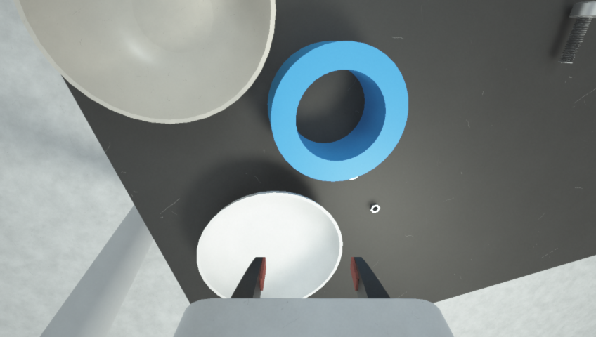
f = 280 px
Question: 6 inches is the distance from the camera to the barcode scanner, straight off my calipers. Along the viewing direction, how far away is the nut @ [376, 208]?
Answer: 13 inches

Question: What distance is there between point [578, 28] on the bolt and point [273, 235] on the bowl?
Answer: 14 inches

